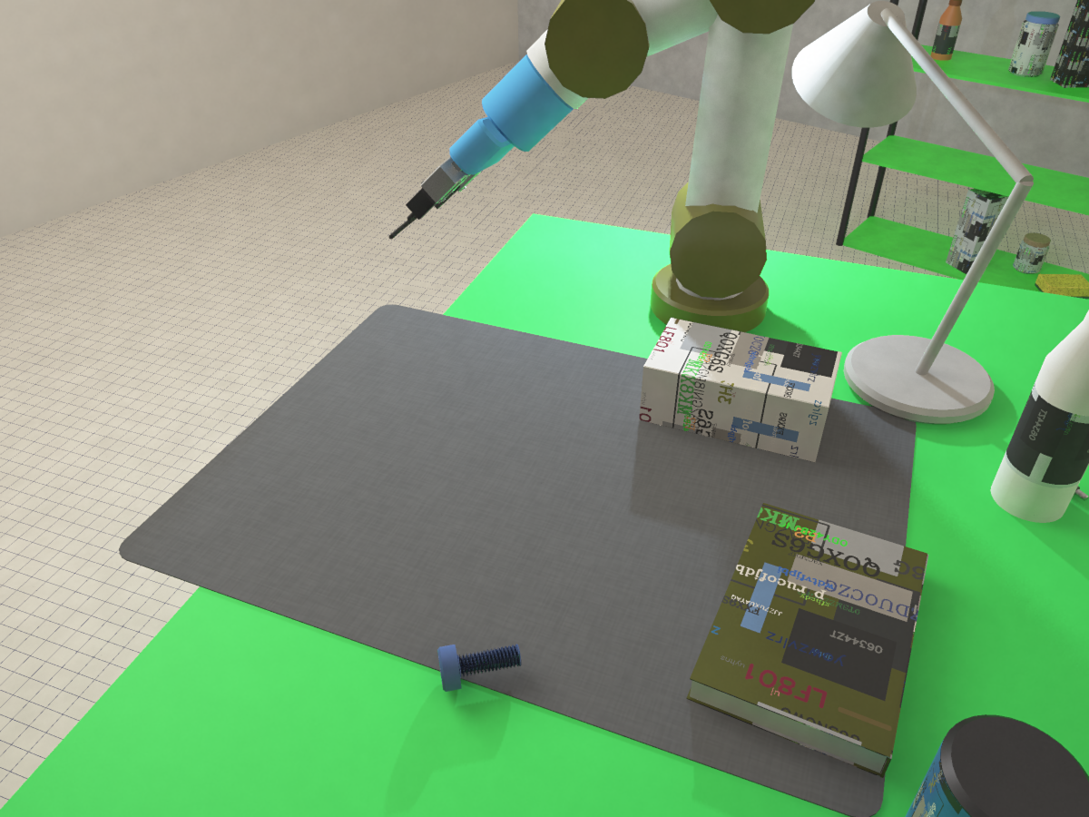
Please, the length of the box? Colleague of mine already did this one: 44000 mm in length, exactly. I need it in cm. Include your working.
44000 mm can't be right, so I'll go by the picture.
Distance ≈ 78.4 cm
Opposite edges: (645, 363), (829, 407)
Size in pixels = √((829 − 645)² + (407 − 363)²) = 189 px
Focal length ≈ 860 px
True size = distance × size in pixels / focal length = 78.4 × 189 / 860 = 17.2 cm
